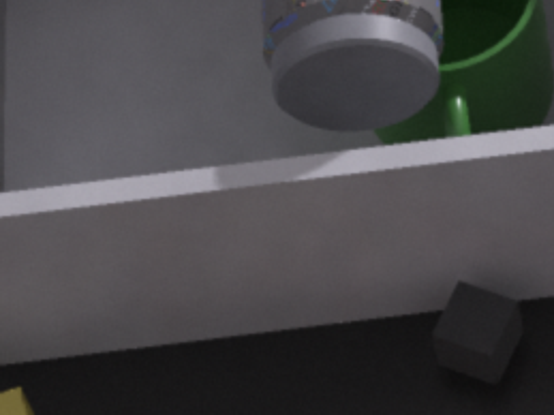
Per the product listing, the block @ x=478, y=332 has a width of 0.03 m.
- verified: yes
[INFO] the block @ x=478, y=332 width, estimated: 0.03 m.
